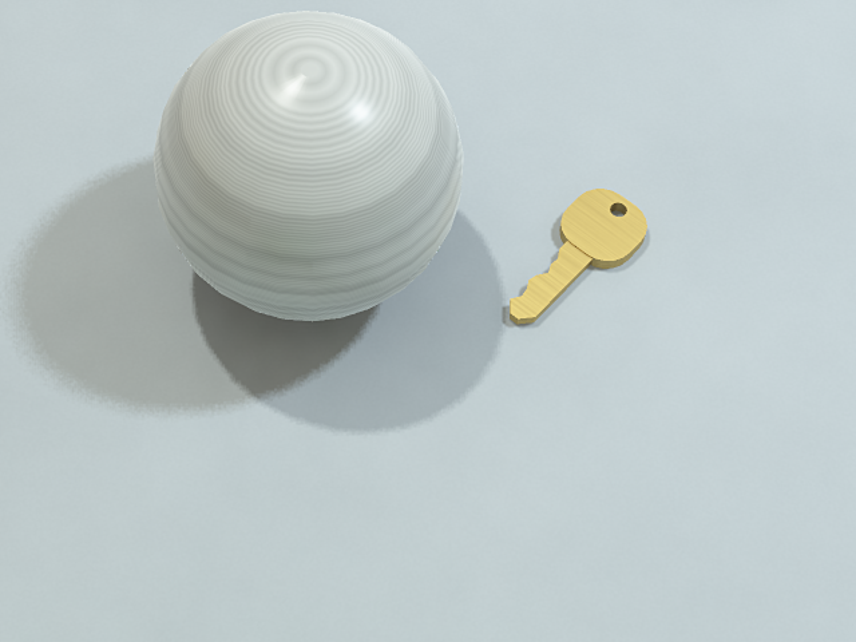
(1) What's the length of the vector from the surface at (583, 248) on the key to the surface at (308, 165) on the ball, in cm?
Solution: 8.7 cm
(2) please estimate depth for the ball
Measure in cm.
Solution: 38.8 cm
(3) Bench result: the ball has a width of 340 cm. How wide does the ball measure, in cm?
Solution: That 340 cm doesn't fit this picture. I'd estimate 6.5 cm.
